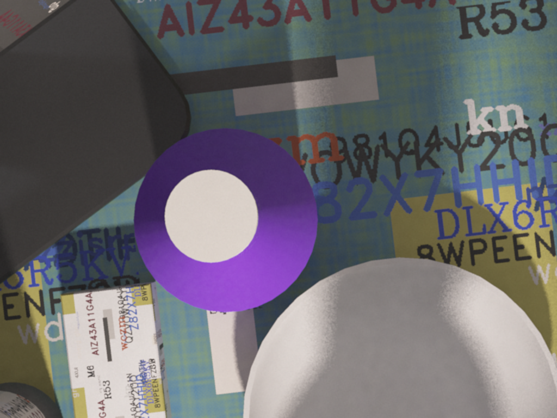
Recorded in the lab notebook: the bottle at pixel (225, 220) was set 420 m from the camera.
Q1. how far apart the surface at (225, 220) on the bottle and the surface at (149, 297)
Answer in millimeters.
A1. 275 millimetres

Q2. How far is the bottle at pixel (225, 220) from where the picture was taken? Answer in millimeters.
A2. That 420 m doesn't fit this picture. I'd estimate 419 millimetres.

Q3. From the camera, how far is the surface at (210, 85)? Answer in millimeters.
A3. 722 millimetres

